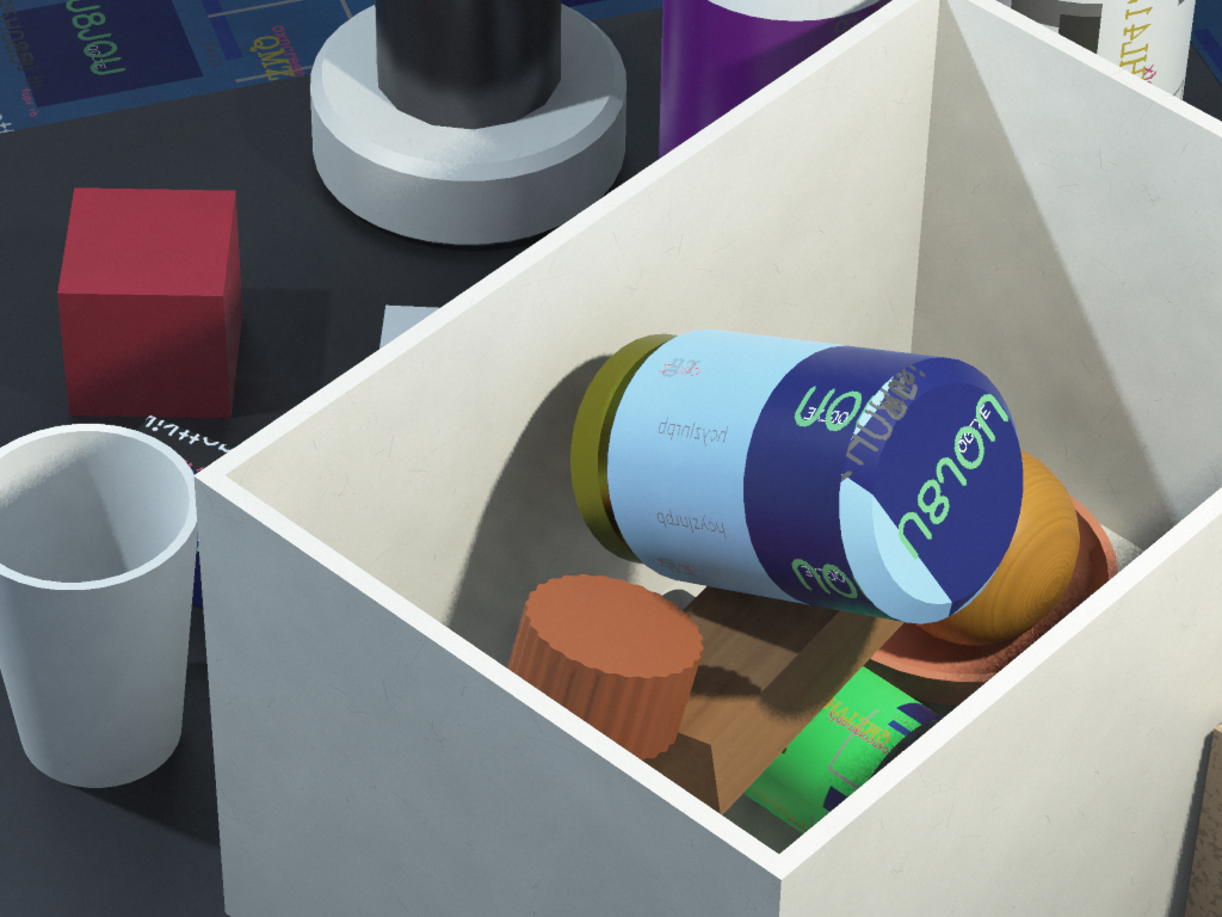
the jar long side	12.7cm
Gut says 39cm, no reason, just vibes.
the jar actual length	12.7cm
